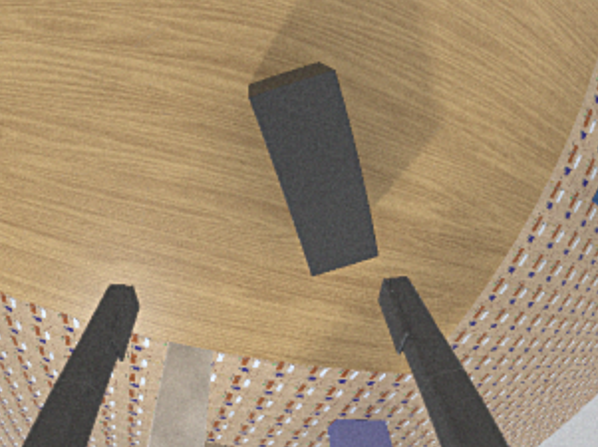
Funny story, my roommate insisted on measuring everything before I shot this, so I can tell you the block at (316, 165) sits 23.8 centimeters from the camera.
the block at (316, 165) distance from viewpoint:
23.8 centimeters
